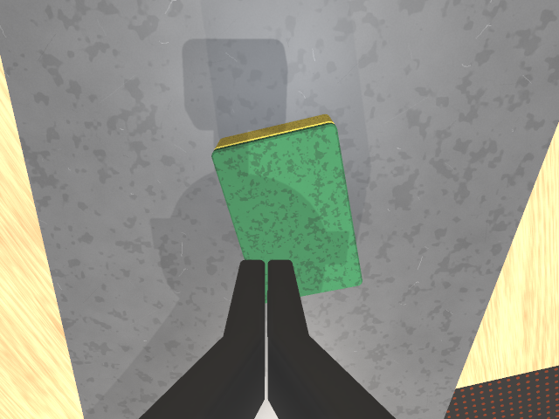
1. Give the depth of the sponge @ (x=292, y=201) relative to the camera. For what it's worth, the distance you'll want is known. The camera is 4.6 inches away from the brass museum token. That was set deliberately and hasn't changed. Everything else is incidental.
8.2 inches
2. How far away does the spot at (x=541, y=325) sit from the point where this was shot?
11.4 inches
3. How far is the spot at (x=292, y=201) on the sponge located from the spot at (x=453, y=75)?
4.6 inches
